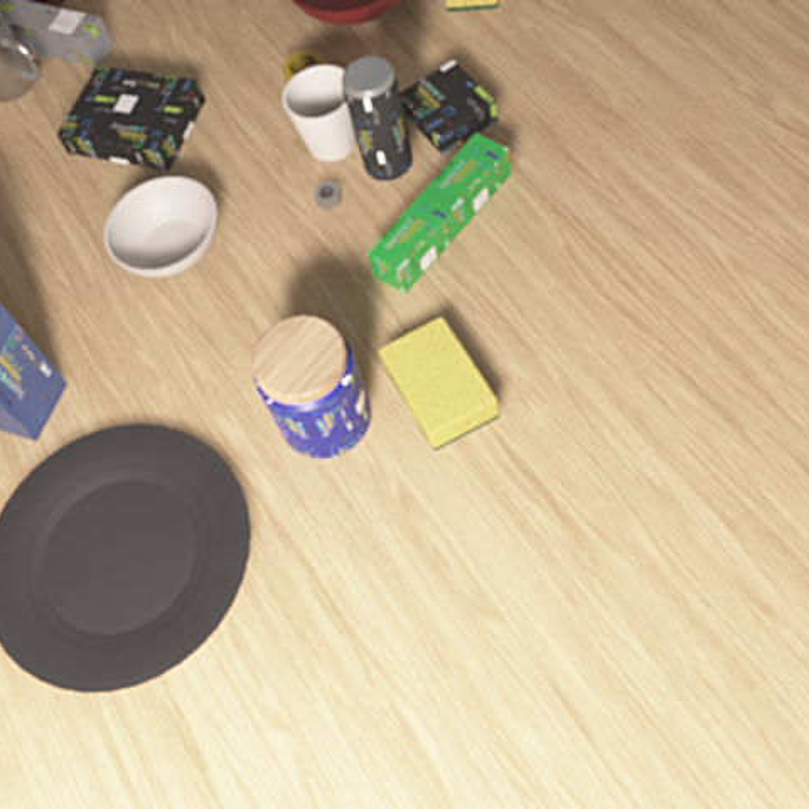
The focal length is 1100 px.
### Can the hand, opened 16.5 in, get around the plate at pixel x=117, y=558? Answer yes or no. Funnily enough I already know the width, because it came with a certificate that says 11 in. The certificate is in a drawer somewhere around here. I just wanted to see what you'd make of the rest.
yes

